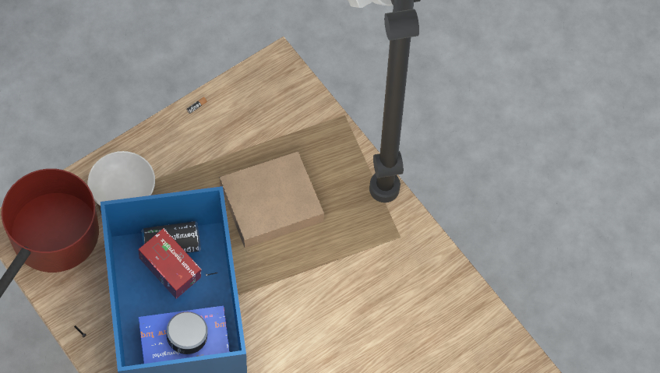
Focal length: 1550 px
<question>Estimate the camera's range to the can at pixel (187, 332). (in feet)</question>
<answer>10.5 ft.</answer>
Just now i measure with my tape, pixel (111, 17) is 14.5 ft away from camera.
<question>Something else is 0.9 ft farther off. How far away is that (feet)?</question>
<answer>15.4 ft.</answer>
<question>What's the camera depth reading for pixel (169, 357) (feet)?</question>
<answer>10.7 ft.</answer>
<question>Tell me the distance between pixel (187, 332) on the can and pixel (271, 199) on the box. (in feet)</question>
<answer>1.3 ft.</answer>
